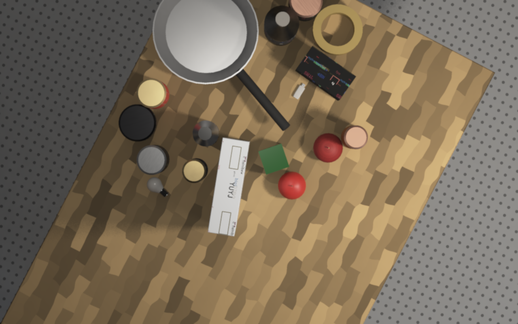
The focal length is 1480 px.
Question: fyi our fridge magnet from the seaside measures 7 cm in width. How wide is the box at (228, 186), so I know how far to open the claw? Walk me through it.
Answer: Distance ≈ 308.9 cm
Edge pixels: (215, 184), (242, 188)
Size in pixels = √((242 - 215)² + (188 - 184)²) = 27 px
Real size = distance · size in pixels / focal length = 308.9 · 27 / 1480 = 5.6 cm
